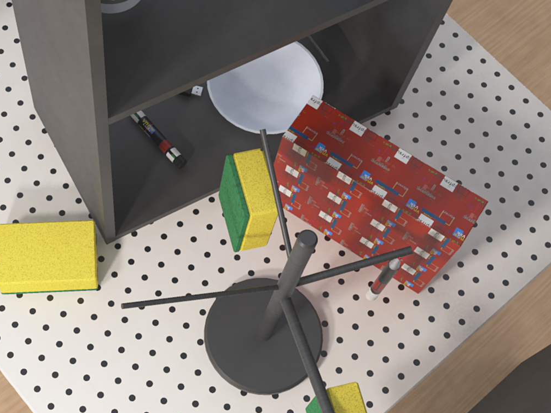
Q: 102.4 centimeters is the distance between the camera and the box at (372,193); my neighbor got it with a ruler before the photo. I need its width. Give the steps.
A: Depth ≈ 102.4 cm, as given
Opposite edges: (280, 141), (457, 250)
Apparent span = √((457 − 280)² + (250 − 141)²) = 208 px
Focal length ≈ 980 px
Real span = depth × apparent span / focal length = 102.4 × 208 / 980 = 21.7 cm
